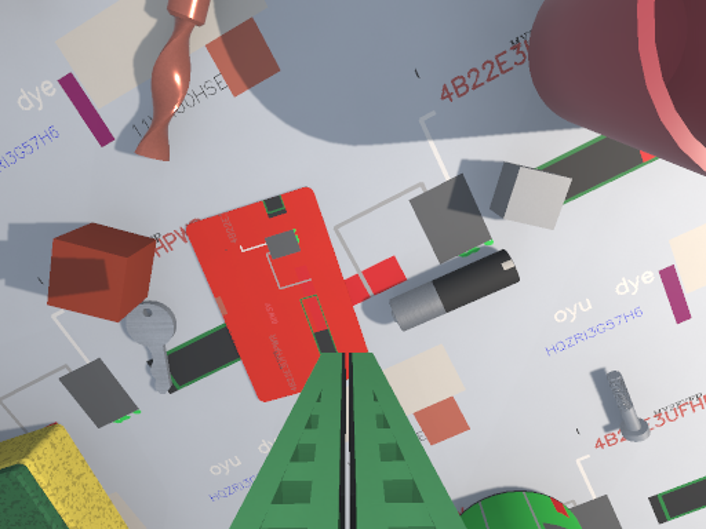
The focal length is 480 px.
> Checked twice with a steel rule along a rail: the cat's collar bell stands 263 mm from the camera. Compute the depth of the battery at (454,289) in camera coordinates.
183 mm
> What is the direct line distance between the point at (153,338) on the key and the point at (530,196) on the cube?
161 mm
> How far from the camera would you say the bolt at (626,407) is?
205 mm
